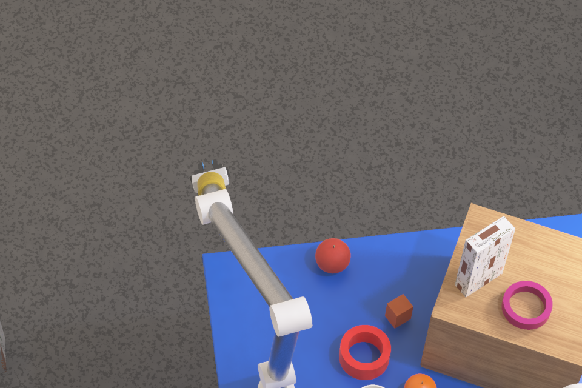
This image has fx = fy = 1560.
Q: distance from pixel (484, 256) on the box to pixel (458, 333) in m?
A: 0.2
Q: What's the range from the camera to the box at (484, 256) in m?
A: 3.13
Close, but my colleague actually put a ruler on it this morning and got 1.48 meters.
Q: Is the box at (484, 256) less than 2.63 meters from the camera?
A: Yes
